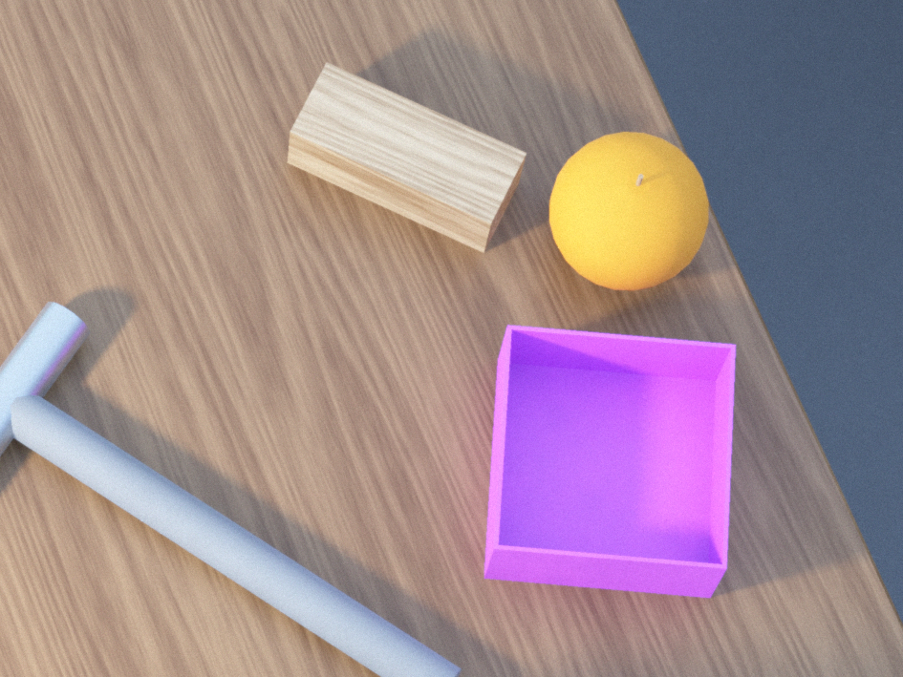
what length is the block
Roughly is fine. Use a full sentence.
The longest visible dimension of the block is 12 cm.
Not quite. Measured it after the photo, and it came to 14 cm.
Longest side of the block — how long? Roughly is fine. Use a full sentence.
The longest visible dimension of the block is 14 cm.
